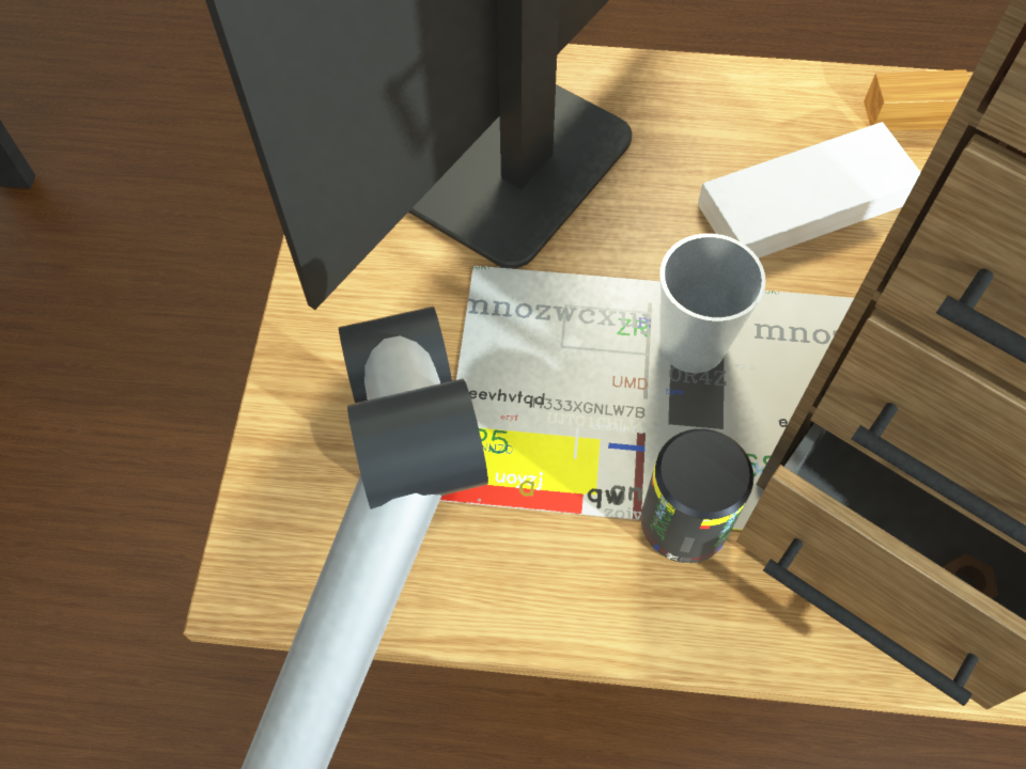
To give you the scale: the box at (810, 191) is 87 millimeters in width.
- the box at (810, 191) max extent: 208 millimeters
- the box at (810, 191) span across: 87 millimeters
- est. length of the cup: 122 millimeters
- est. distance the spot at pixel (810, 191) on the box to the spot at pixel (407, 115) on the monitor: 410 millimeters
